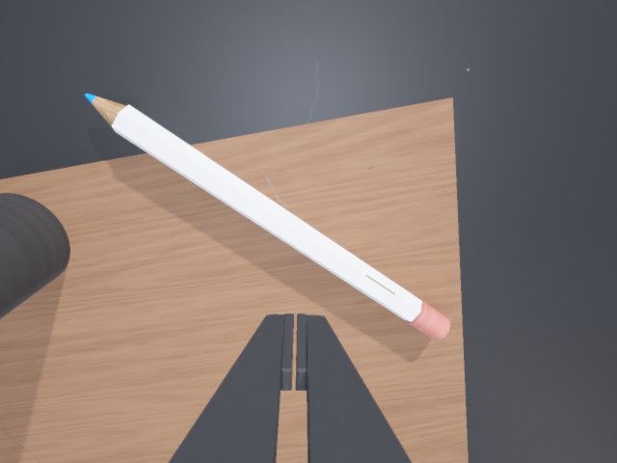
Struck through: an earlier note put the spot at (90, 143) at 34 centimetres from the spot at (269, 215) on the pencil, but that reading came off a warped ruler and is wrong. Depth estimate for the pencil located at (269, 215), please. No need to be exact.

13 centimetres

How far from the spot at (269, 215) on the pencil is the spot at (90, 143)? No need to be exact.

7 centimetres

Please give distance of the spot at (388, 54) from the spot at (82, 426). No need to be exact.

20 centimetres

